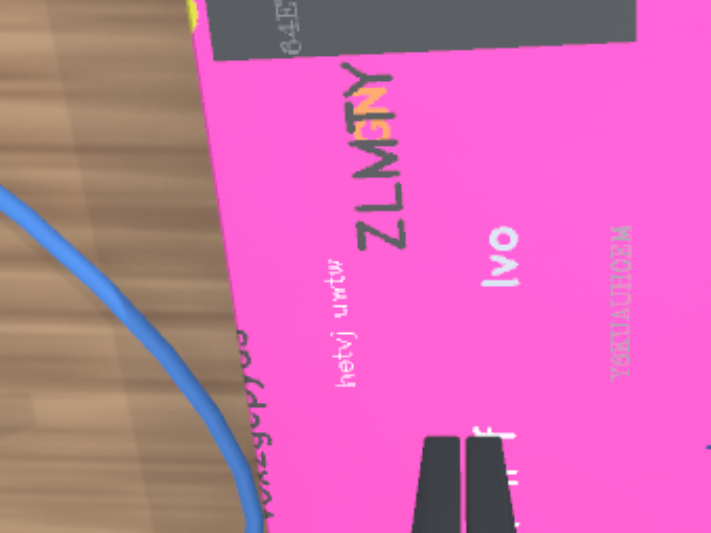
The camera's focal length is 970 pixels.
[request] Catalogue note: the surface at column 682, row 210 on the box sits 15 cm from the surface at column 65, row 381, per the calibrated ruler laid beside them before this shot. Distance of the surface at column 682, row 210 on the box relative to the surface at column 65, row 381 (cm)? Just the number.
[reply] 15
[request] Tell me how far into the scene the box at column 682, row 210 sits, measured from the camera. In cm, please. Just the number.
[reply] 17.1
